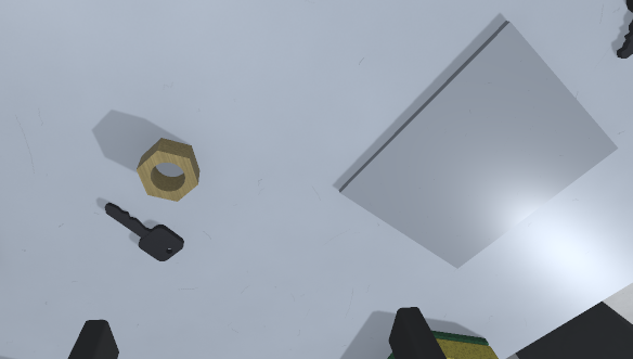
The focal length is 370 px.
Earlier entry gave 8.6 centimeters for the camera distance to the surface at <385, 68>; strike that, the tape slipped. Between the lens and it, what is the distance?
About 17.9 centimeters.
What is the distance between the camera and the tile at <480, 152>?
About 21.3 centimeters.
